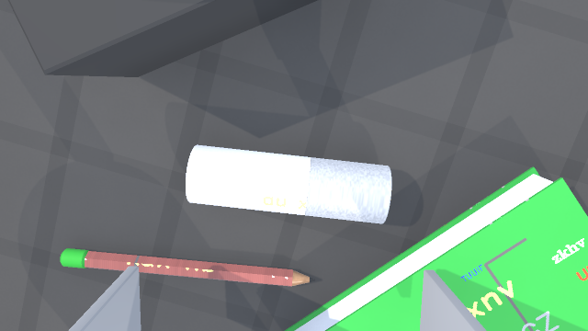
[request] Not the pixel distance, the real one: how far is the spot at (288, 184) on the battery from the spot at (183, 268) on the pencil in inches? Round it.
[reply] Looks like 2 in.
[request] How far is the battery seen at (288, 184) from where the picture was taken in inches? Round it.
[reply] Maybe 6 in.
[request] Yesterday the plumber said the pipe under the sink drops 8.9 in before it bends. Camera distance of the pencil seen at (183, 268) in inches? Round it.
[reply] 7 in.
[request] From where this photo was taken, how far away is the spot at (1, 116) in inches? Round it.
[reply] Close to 6 in.
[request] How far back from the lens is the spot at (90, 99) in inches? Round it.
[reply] Approximately 6 in.
